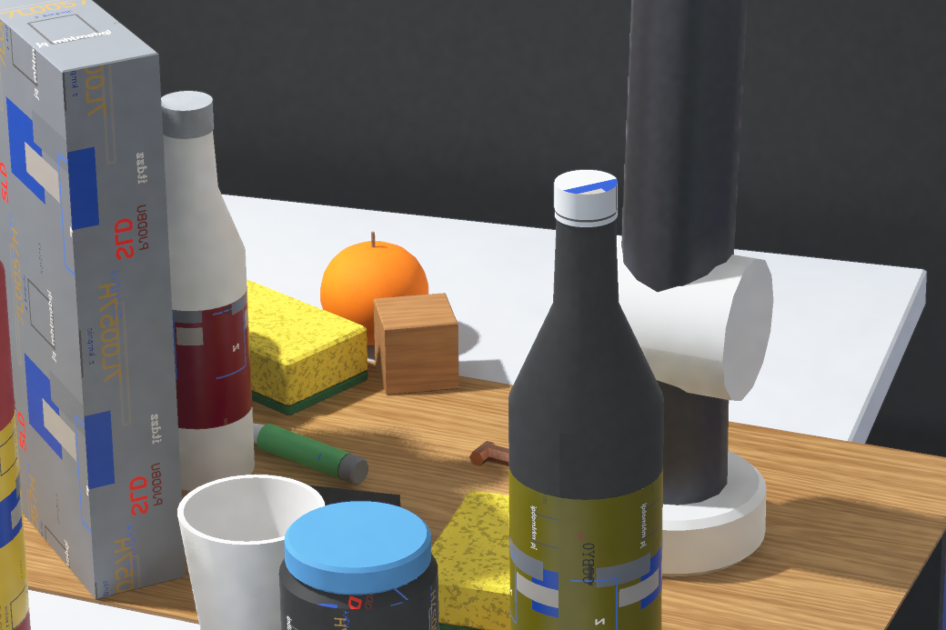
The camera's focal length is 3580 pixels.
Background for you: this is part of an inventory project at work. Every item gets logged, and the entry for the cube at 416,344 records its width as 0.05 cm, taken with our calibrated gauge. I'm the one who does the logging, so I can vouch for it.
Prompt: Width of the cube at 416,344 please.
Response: 0.05 cm can't be right. It looks like about 0.05m.

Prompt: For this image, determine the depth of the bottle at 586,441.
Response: 1.72m

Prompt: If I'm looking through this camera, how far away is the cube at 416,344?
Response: 2.17m

